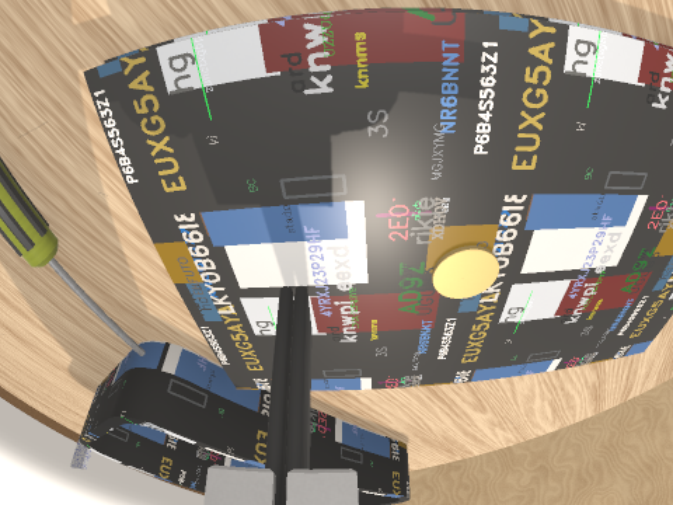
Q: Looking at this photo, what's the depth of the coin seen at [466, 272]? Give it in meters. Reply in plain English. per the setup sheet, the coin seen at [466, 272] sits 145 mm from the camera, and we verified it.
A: The camera sees the coin seen at [466, 272] at a depth of 0.145 m.
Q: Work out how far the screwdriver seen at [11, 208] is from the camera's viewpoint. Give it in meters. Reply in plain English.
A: The range from the camera to the screwdriver seen at [11, 208] is 0.127 m.
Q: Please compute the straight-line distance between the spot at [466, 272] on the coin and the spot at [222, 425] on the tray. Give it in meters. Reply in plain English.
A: The Euclidean distance from the spot at [466, 272] on the coin to the spot at [222, 425] on the tray measures 0.172 m.
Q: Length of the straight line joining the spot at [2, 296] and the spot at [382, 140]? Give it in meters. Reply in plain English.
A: The direct distance between the spot at [2, 296] and the spot at [382, 140] works out to 0.293 m.
